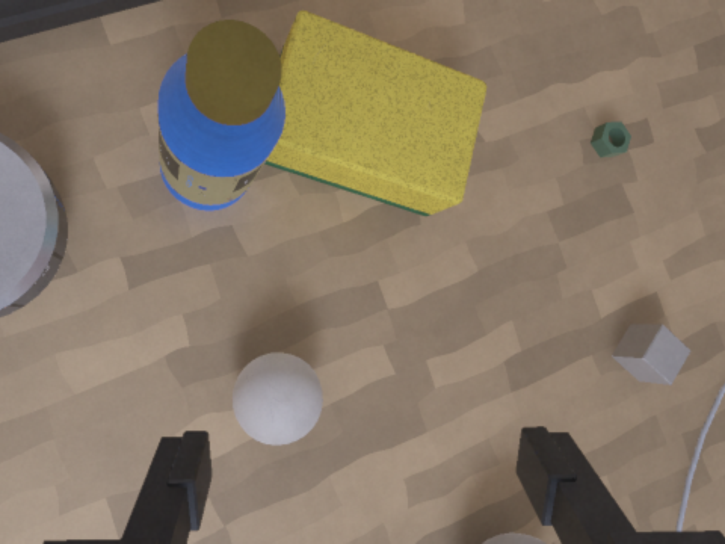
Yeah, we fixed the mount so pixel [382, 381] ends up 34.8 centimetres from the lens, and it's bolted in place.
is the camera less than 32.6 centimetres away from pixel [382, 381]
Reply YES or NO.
NO

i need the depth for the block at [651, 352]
37.9 centimetres

